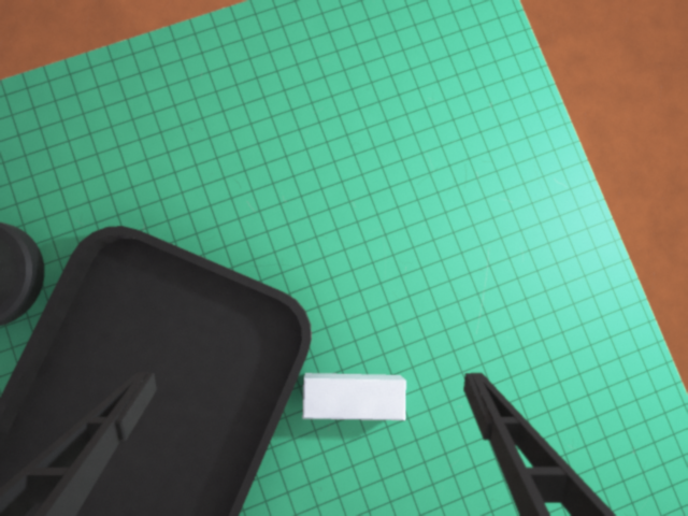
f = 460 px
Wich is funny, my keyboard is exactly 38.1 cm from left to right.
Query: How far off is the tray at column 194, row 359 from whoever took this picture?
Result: around 38.9 cm
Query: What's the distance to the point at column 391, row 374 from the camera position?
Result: around 39.7 cm
